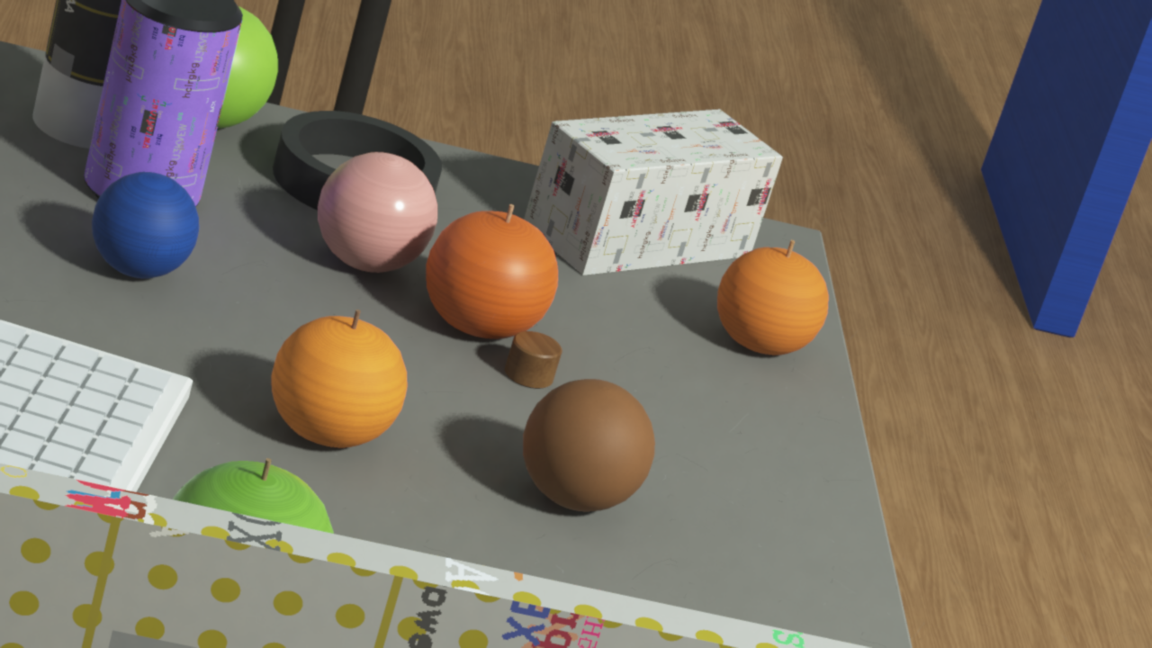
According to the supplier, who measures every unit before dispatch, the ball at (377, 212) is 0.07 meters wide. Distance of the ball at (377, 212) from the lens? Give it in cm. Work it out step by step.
Actual size ≈ 7.0 cm (as stated)
Edges: (335, 170), (419, 254)
Size in pixels = √((419 − 335)² + (254 − 170)²) = 119 px
Focal length ≈ 3110 px
Distance from the camera = focal length × actual size ÷ size in pixels = 3110 × 7.0 ÷ 119 = 182.9 cm
